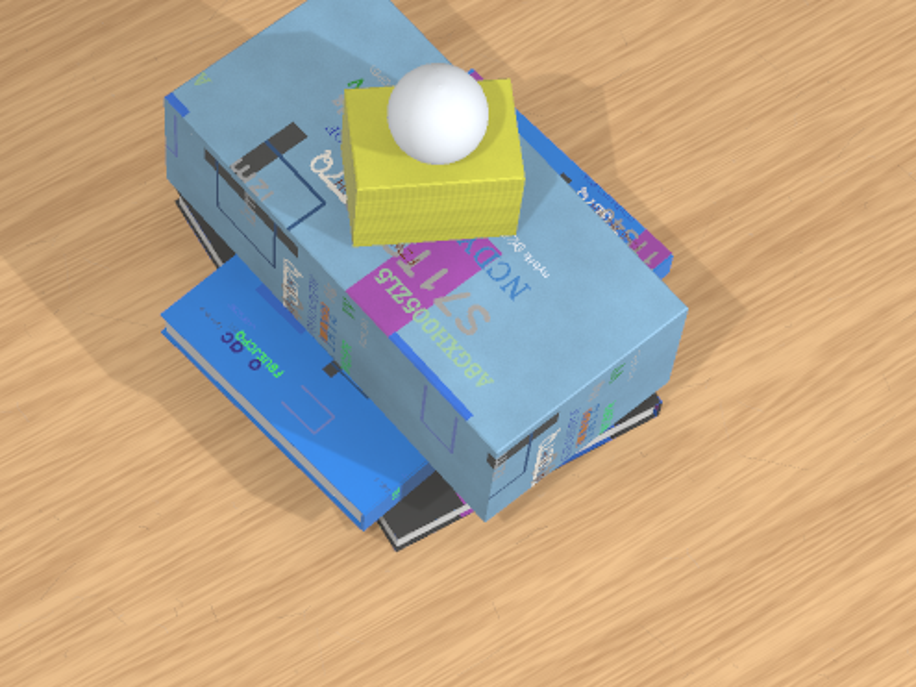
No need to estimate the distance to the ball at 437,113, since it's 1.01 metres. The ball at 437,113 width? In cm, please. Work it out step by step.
Depth = 101.0 cm, as given
Opposite edges: (387, 113), (487, 113)
Apparent span = 487 - 387 = 100 px
Focal length ~ 3290 px
Actual span = depth * apparent span / focal length = 101.0 * 100 / 3290 = 3.1 cm
